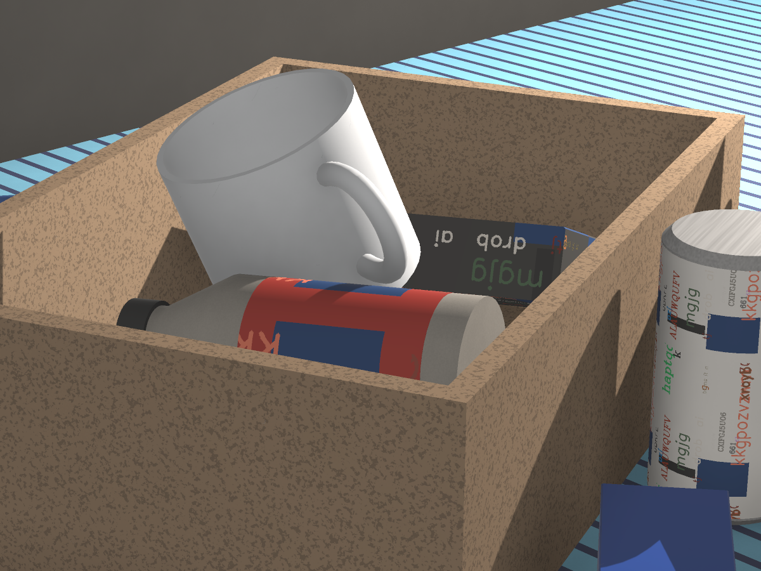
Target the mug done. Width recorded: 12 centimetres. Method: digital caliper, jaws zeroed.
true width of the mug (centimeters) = 12
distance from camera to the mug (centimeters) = 119
